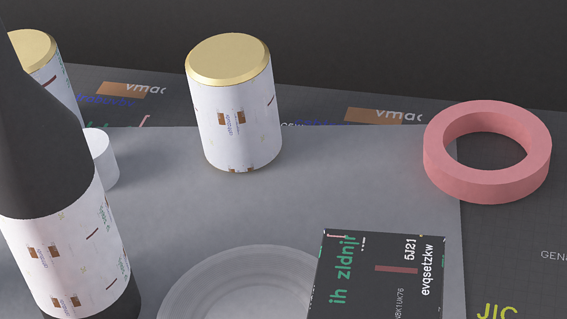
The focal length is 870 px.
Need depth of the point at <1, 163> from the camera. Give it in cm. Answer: 54.4cm.
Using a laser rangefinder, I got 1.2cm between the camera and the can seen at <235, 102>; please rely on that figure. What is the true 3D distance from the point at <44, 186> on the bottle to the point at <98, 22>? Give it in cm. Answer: 75.1cm.
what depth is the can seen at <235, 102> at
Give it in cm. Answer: About 73.8cm, going by the photo. Is 1.2cm a typo?
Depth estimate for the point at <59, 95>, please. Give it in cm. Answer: 80.2cm.
